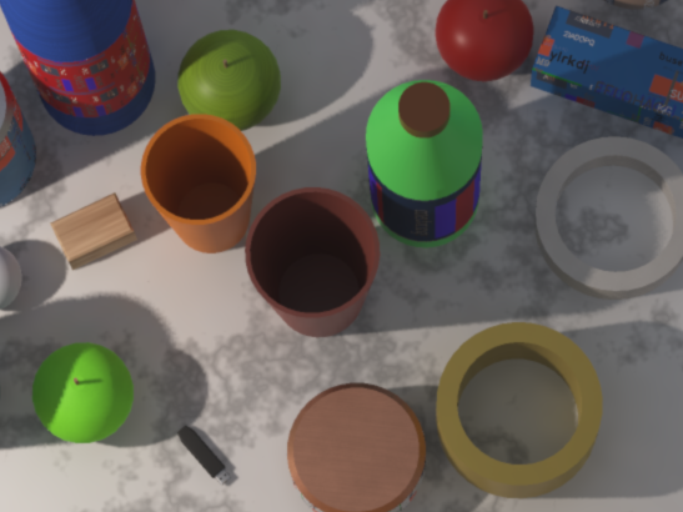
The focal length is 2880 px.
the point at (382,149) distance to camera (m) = 1.69
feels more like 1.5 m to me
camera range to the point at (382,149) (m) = 1.69
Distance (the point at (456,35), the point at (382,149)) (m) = 0.14
